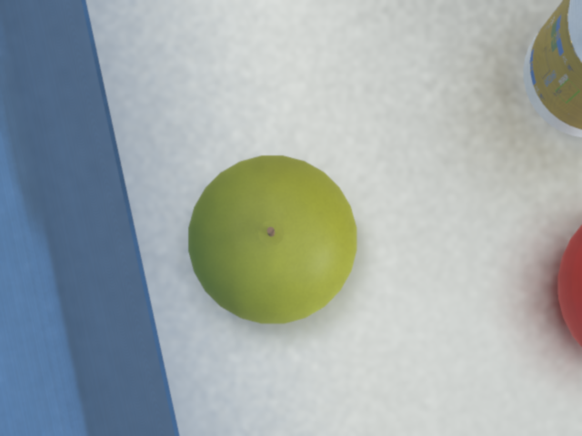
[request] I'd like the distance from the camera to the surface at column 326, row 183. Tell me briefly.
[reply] Somewhere near 47 centimetres.
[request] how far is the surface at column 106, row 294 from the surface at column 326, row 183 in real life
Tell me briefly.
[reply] It's about 23.4 centimetres.
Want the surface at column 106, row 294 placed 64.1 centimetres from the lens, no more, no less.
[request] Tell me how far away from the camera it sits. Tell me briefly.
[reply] Approximately 67.2 centimetres.
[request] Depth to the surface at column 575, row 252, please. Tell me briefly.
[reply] I'd estimate 46.7 centimetres.
